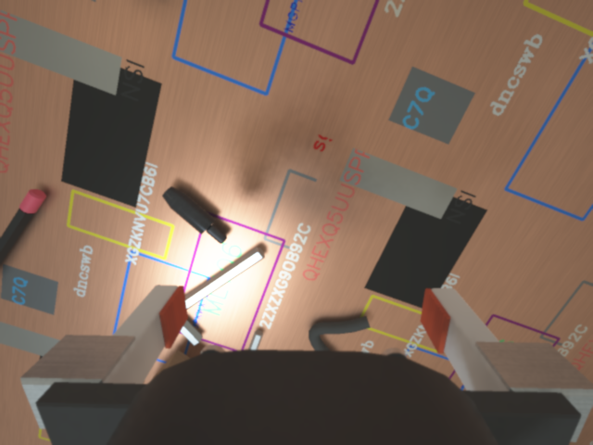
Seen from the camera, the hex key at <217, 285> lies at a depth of 167 millimetres.
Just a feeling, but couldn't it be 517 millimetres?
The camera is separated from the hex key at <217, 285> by 167 millimetres.
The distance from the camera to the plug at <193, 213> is 151 millimetres.
